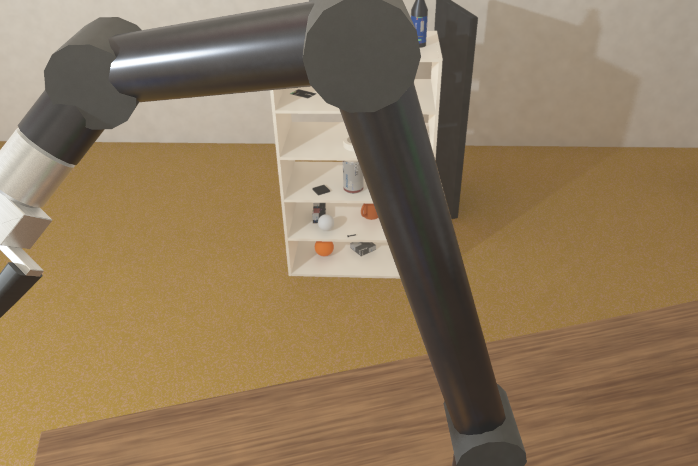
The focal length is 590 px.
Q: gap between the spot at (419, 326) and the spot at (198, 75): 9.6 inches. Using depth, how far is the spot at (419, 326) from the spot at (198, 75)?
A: 9.6 inches
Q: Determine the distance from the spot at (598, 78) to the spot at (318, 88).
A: 125.8 inches
